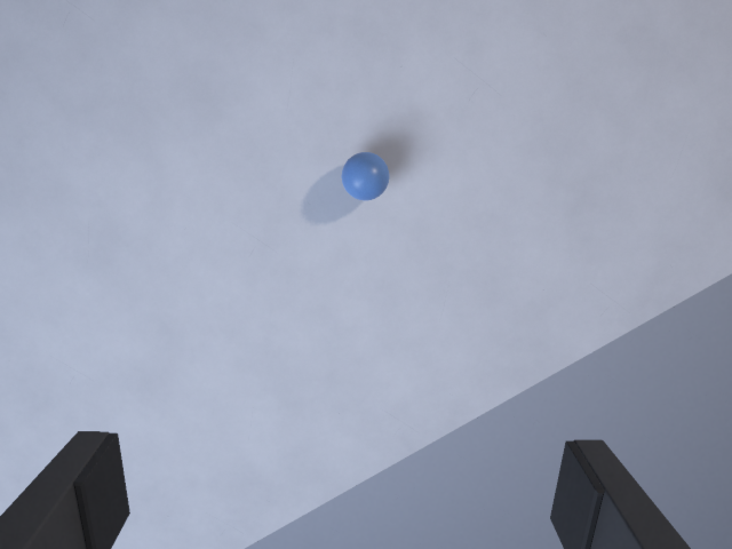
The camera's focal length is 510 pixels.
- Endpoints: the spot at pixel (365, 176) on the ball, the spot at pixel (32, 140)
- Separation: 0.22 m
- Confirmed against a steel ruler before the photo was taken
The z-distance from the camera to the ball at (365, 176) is 0.31 m.
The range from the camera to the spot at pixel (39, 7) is 0.31 m.
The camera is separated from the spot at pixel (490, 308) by 0.36 m.
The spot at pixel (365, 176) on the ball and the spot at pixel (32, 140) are 0.22 m apart.
